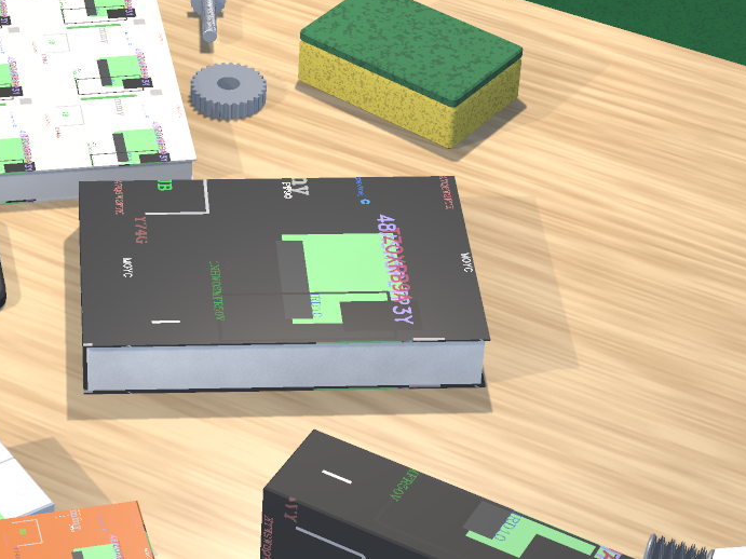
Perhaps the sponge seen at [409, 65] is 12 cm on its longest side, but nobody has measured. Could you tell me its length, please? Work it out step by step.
Distance from the camera: about 137.4 cm
Edges: (311, 23), (505, 106)
Apparent size = sqrt((505 - 311)^2 + (106 - 23)^2) = 211 px
Focal length: about 2680 px
Actual size = distance from the camera * apparent size / focal length = 137.4 * 211 / 2680 = 10.8 cm
